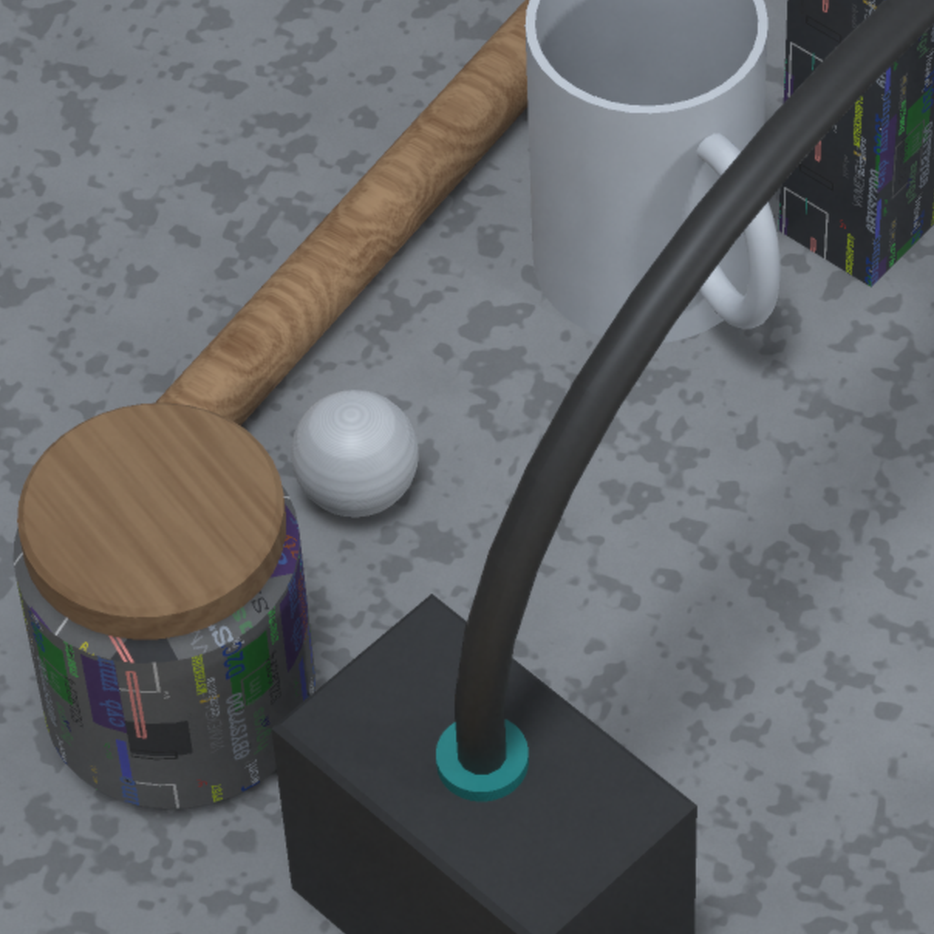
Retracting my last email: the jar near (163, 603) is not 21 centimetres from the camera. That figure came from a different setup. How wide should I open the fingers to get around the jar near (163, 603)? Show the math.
Distance: about 119.9 cm
Edge pixels: (27, 628), (303, 582)
Size in the image = sqrt((303 - 27)^2 + (628 - 582)^2) = 280 px
Focal length: about 4180 px
True size = distance * size in the image / focal length = 119.9 * 280 / 4180 = 8.0 cm
